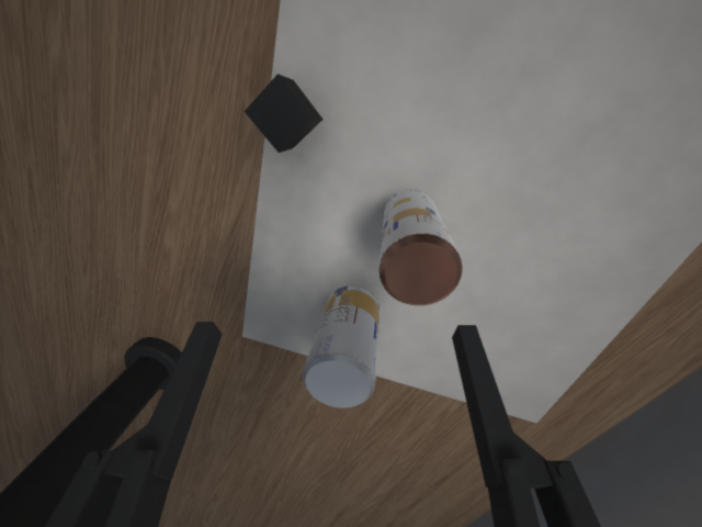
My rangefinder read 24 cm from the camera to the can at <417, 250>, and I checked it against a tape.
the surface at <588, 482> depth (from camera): 67.3 cm
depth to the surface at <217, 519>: 91 cm
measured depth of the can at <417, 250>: 24 cm
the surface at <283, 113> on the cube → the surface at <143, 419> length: 80.6 cm
